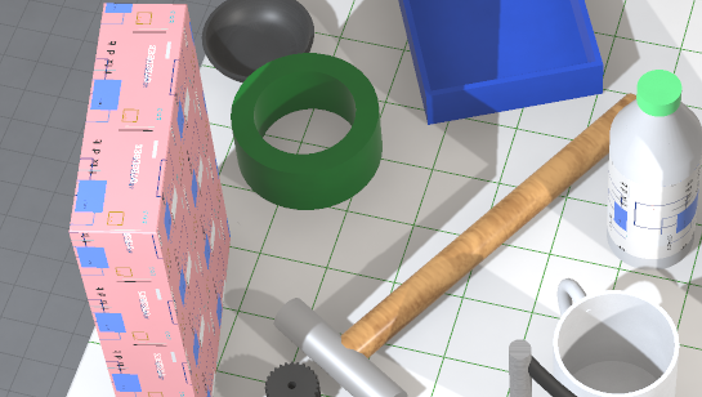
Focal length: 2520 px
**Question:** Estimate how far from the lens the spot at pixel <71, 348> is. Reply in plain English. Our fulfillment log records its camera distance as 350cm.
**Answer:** Based on your figure, 350cm.

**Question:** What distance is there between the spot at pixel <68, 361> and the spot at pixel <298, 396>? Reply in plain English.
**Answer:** 129cm

